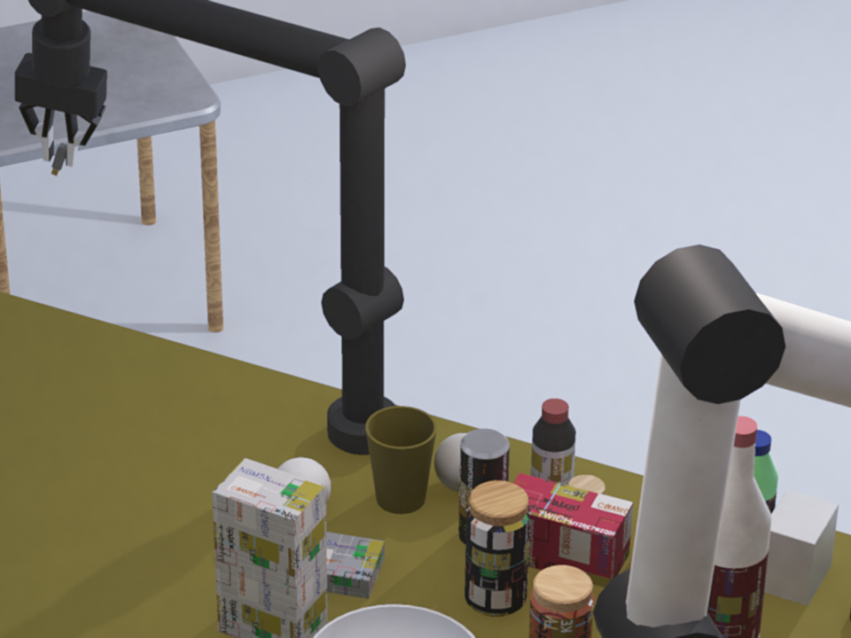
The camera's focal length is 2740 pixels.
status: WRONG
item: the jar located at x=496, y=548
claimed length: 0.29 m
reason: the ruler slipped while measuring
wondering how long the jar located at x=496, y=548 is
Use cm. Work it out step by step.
Distance ≈ 288.9 cm
Endpoints: (495, 616), (499, 481)
Apparent span = √((499 - 495)² + (616 - 481)²) = 135 px
Real span = distance × apparent span / focal length = 288.9 × 135 / 2740 = 14.2 cm
